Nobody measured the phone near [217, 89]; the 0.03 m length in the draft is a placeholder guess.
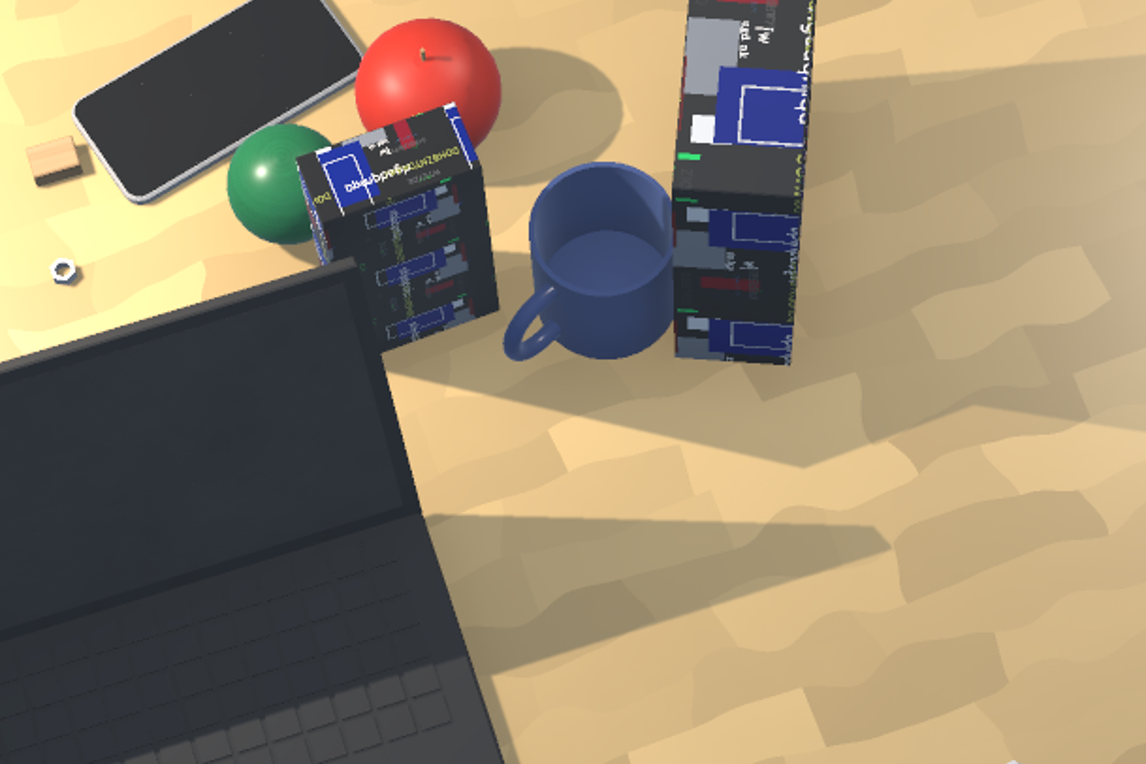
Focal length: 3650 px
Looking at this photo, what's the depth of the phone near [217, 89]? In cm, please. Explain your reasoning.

Actual size ≈ 15.7 cm
Opposite edges: (100, 159), (338, 18)
Size in pixels = √((338 − 100)² + (159 − 18)²) = 277 px
Depth = focal length × actual size ÷ size in pixels = 3650 × 15.7 ÷ 277 = 206.9 cm
